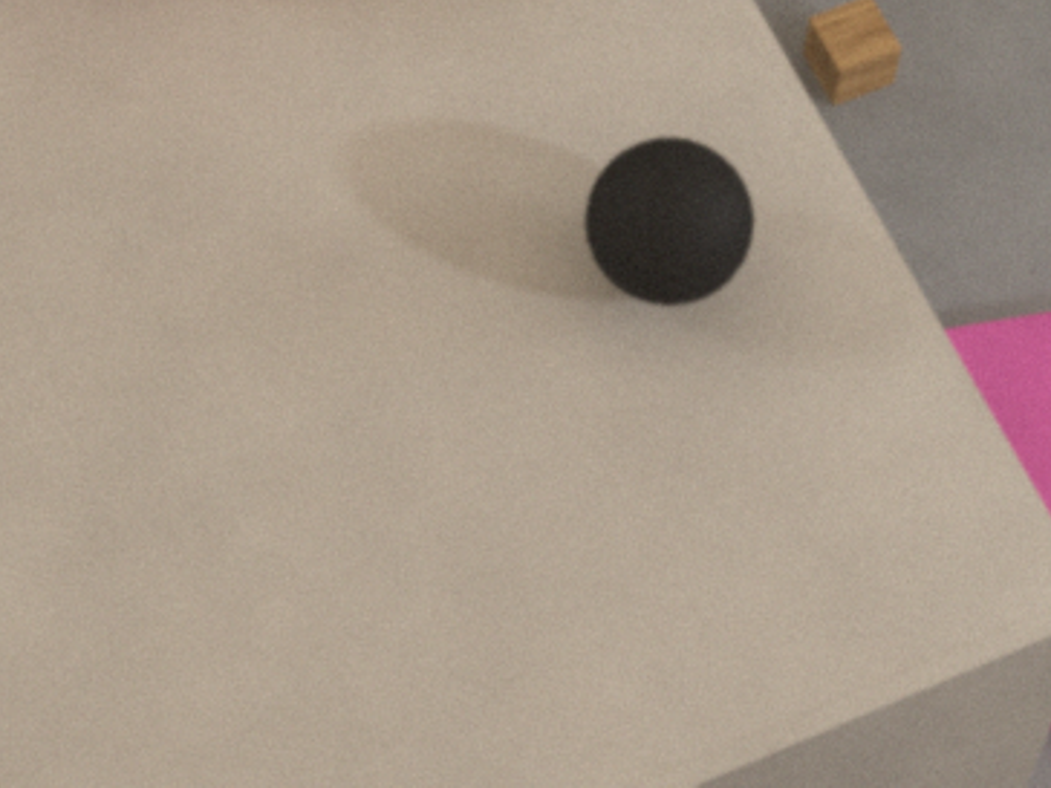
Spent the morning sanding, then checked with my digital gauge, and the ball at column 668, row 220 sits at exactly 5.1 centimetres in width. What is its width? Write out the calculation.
Physical span = 5.1 cm (from the question)
So the width is 5.1 cm.
